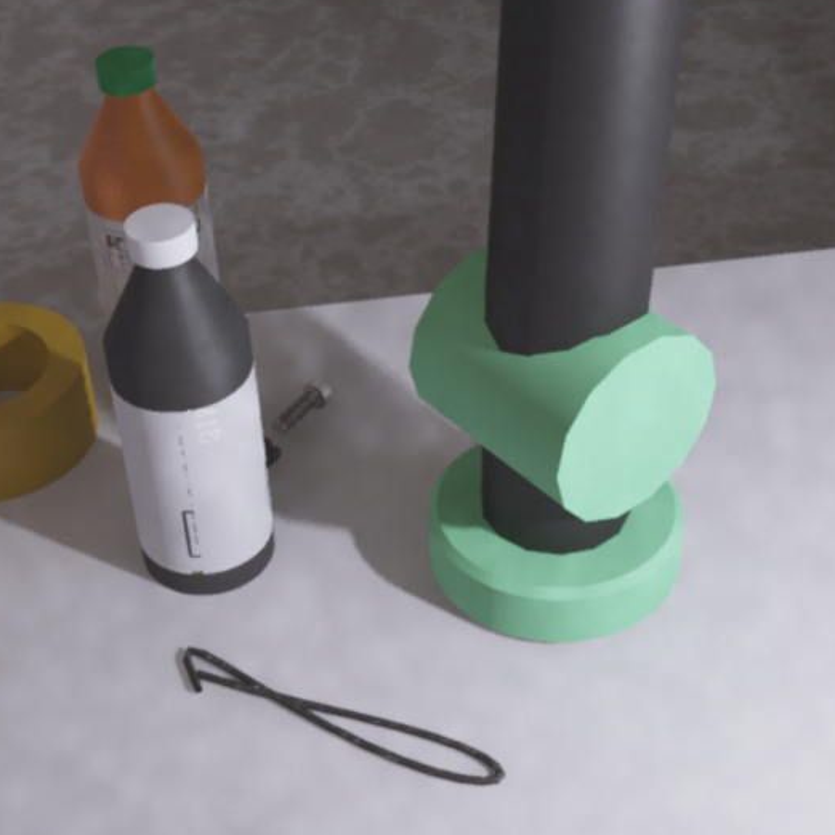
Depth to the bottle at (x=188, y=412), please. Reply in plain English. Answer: Roughly 72.7cm from the viewpoint.
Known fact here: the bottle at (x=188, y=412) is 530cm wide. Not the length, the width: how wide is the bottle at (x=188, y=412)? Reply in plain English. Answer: Roughly 6.3cm. The 530cm figure must have the wrong number or unit.
